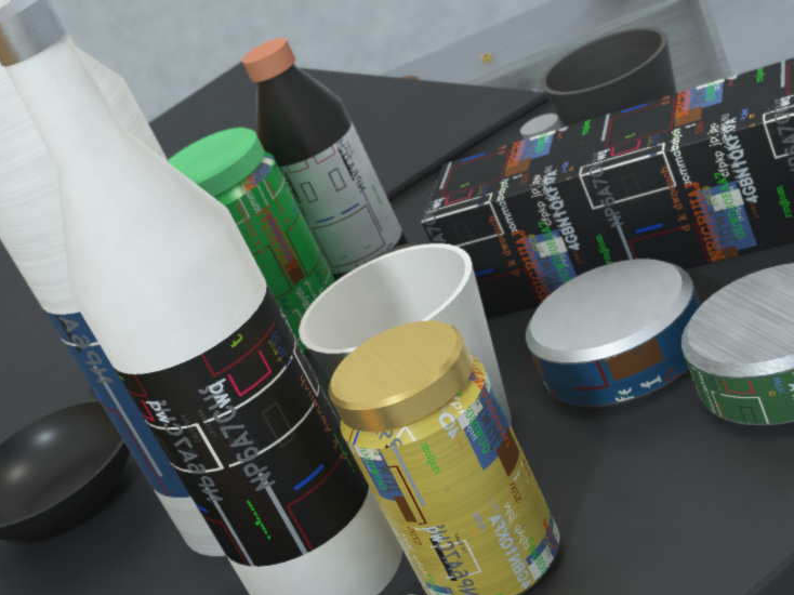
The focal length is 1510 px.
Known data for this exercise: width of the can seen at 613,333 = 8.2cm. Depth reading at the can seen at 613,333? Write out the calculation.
True size ≈ 8.2 cm (given)
Endpoints: (537, 366), (698, 301)
Size in the image = √((698 − 537)² + (366 − 301)²) = 174 px
Distance from the camera = focal length × true size ÷ size in the image = 1510 × 8.2 ÷ 174 = 71.2 cm
